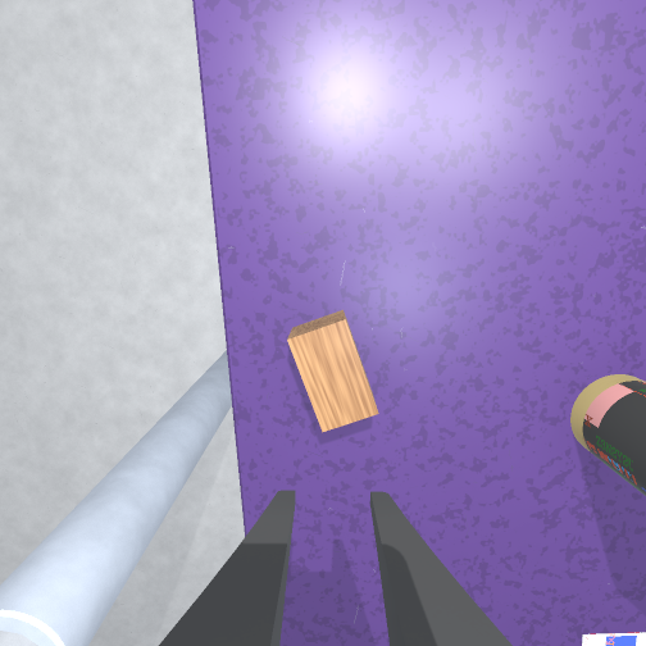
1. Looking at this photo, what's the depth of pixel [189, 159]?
1175 mm from the camera.
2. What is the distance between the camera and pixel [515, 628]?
The depth is 333 mm.
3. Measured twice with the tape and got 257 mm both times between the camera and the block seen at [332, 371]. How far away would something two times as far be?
That would be 514 mm.
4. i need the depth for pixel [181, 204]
1194 mm.
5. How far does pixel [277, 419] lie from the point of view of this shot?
304 mm from the camera.
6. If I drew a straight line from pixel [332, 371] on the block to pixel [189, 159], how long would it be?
Straight line: 1092 mm.
